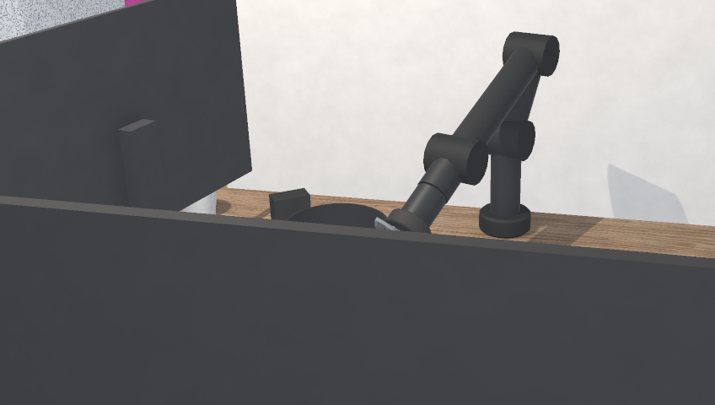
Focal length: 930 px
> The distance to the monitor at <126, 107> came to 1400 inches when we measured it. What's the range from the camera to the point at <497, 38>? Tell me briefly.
Somewhere near 72.6 inches.
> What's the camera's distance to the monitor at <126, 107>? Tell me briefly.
It looks closer to 55 inches, so I'd double-check that 1400 inches.
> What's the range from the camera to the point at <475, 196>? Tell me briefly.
Depth: 78.5 inches.
